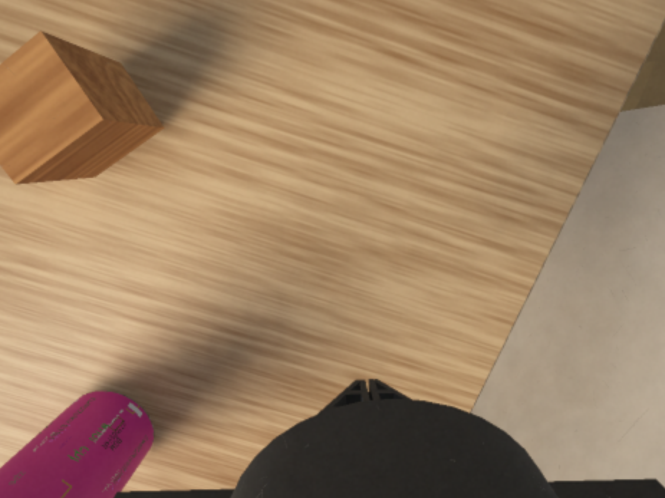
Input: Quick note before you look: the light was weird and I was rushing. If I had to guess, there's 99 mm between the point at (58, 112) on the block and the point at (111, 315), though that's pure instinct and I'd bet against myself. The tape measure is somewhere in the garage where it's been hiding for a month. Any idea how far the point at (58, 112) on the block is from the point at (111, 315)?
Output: Straight line: 116 mm.
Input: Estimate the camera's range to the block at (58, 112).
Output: 150 mm, roughly.
